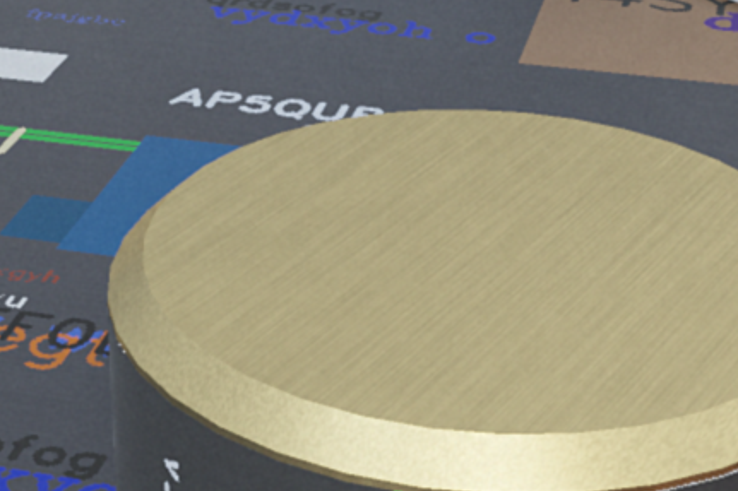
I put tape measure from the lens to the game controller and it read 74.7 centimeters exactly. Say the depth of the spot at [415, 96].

The depth is 34 centimeters.

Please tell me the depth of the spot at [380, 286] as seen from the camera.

Around 20.4 centimeters.

